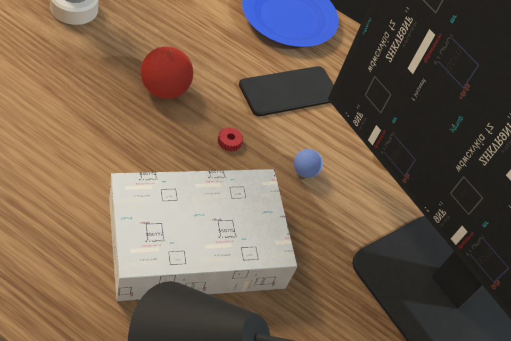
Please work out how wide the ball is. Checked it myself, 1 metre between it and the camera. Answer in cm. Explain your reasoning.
Distance ≈ 100.0 cm (as stated)
Edges: (298, 173), (318, 153)
Size in the image = √((318 - 298)² + (173 - 153)²) = 28 px
Focal length ≈ 690 px
True size = distance × size in the image / focal length = 100.0 × 28 / 690 = 4.1 cm
